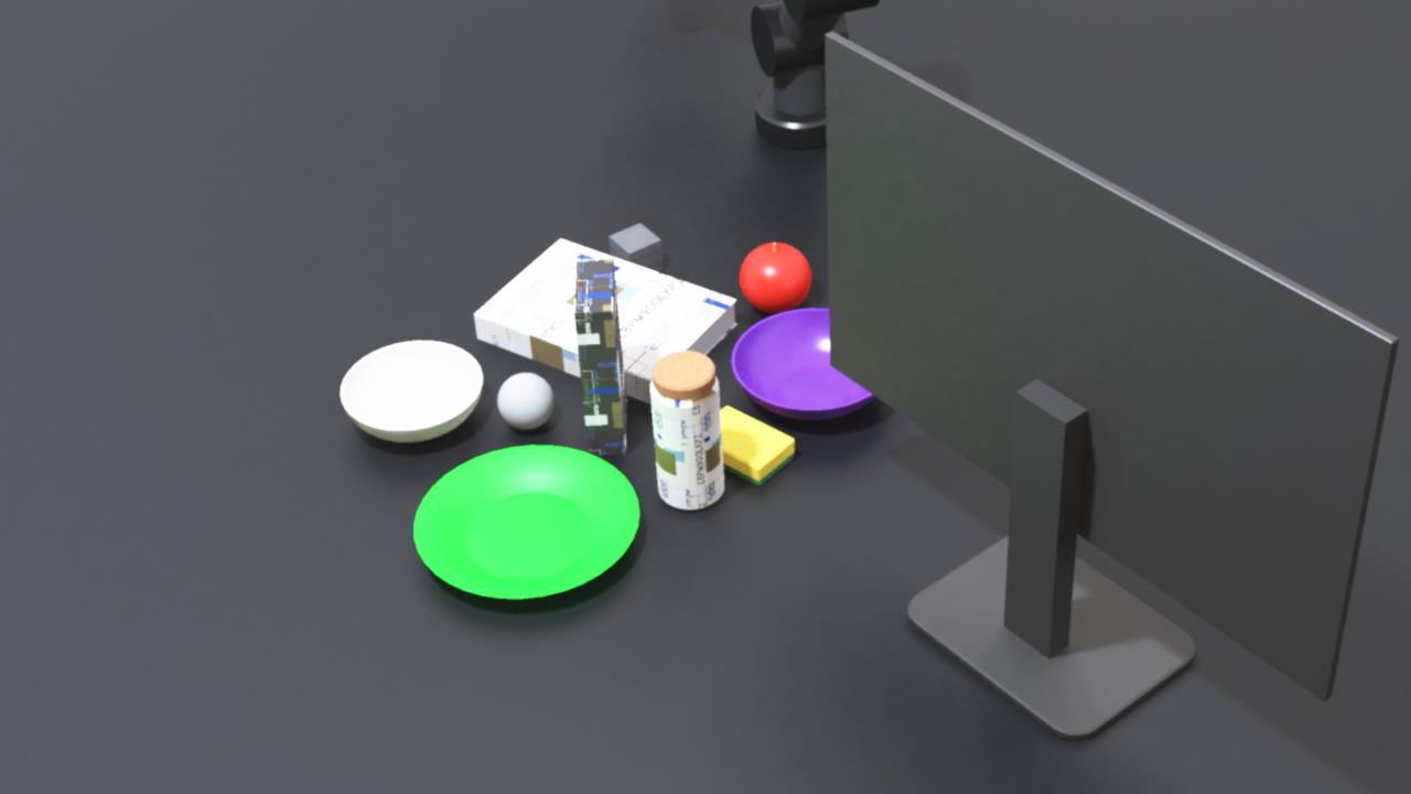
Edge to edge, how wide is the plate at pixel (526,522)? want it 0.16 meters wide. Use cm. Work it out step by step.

Distance ≈ 210.8 cm
Edge pixels: (416, 521), (637, 521)
Apparent size = 637 − 416 = 221 px
Focal length ≈ 2230 px
True size = distance × apparent size / focal length = 210.8 × 221 / 2230 = 20.9 cm
